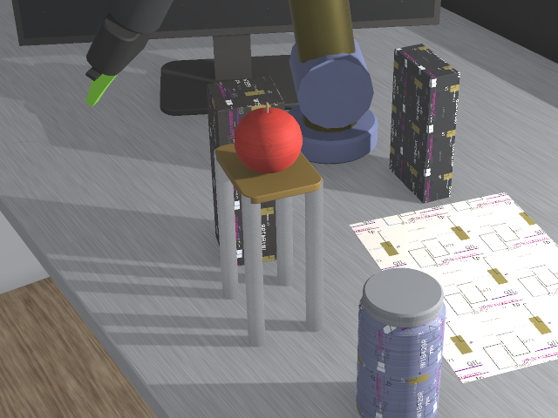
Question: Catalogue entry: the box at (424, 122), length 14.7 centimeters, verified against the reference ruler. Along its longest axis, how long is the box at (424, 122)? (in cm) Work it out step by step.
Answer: Actual size ≈ 14.7 cm, as given
Answer: 14.7 cm
